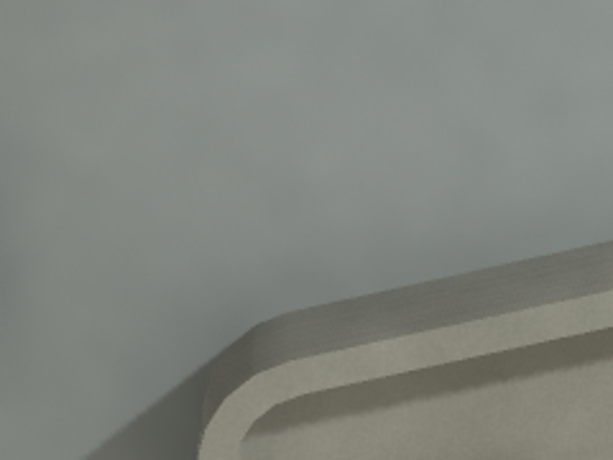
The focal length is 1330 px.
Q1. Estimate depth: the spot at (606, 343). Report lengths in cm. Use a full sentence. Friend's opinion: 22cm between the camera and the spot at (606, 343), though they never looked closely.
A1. Relative to the camera, the spot at (606, 343) sits at a depth of 26cm.

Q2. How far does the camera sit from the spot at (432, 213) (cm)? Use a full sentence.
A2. Relative to the camera, the spot at (432, 213) sits at a depth of 25cm.

